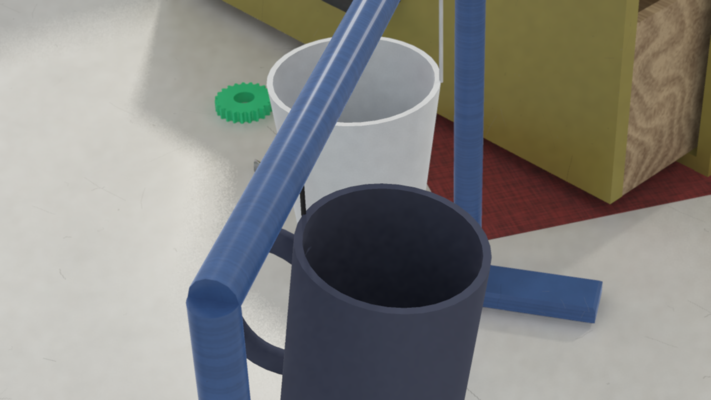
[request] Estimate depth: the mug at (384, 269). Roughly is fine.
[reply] 0.58 m
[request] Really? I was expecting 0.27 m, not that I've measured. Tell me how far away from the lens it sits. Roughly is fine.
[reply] 0.58 m
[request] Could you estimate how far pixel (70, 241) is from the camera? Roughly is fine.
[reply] 0.97 m
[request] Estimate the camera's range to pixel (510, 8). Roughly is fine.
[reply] 0.96 m
